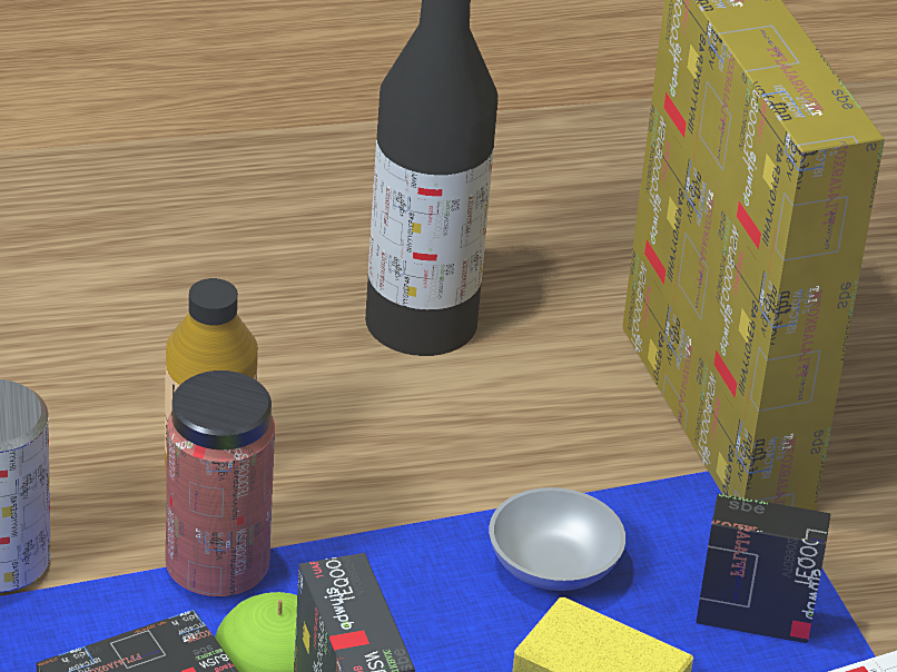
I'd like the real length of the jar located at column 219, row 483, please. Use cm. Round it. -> 14
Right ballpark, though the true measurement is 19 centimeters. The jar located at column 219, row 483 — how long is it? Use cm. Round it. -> 19
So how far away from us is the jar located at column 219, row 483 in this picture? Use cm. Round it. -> 261
